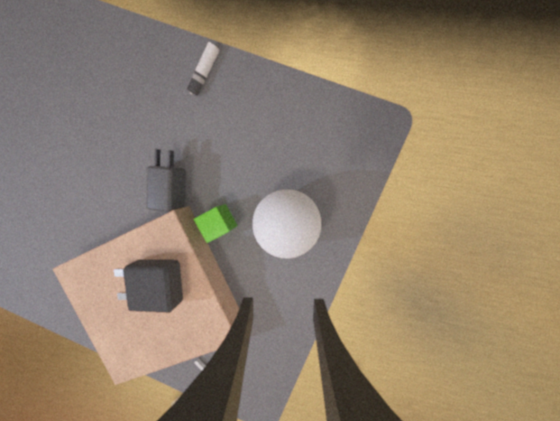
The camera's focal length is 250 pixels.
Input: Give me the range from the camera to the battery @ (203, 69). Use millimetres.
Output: 219
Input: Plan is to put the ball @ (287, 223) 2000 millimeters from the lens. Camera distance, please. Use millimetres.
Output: 180
